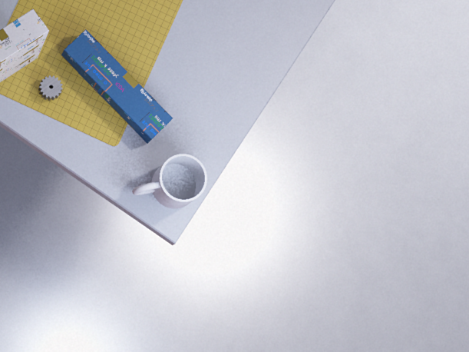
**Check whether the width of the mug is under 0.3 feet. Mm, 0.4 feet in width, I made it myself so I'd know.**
nope

